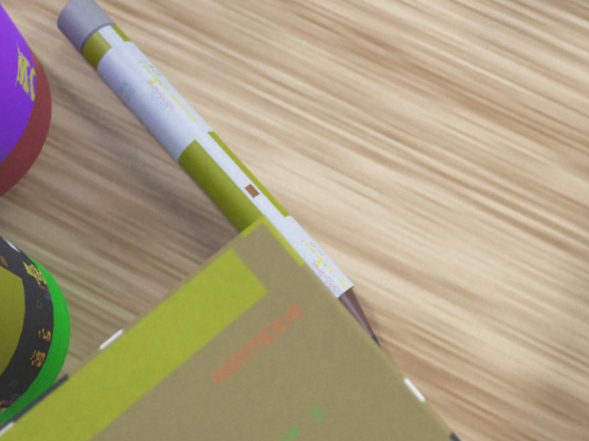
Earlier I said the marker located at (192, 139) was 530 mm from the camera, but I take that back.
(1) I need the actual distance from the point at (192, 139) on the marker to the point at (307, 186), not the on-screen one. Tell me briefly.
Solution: The distance is about 33 mm.
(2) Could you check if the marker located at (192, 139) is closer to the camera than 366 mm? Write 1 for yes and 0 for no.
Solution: 1
